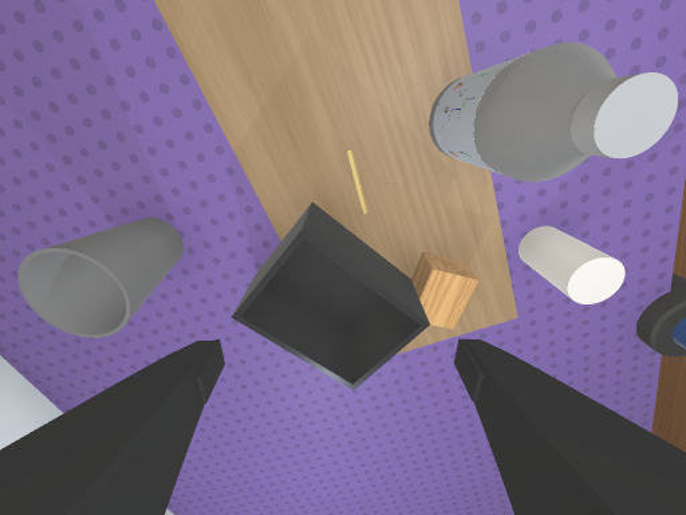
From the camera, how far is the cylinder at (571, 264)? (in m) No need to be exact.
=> 0.25 meters
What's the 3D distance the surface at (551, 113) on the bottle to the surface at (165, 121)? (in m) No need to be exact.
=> 0.3 meters
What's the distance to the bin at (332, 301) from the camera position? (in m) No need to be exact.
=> 0.35 meters
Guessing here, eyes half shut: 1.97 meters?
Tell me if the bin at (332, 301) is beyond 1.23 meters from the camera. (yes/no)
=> no
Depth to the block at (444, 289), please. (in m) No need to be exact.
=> 0.3 meters
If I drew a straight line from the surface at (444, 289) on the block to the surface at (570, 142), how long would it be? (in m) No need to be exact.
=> 0.18 meters
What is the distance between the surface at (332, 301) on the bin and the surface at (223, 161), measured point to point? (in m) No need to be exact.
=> 0.19 meters
